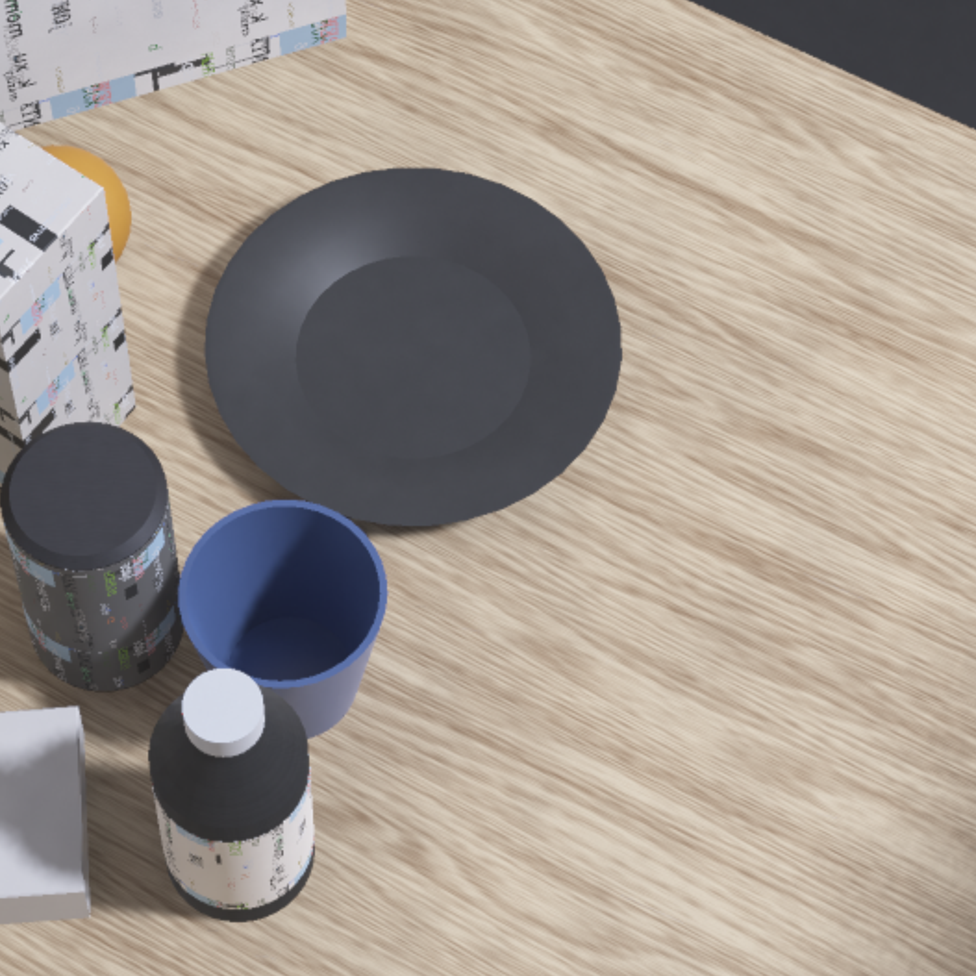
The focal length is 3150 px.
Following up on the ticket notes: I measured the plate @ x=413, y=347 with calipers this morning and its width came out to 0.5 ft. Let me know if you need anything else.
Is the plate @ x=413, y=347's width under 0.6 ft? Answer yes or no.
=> Yes.
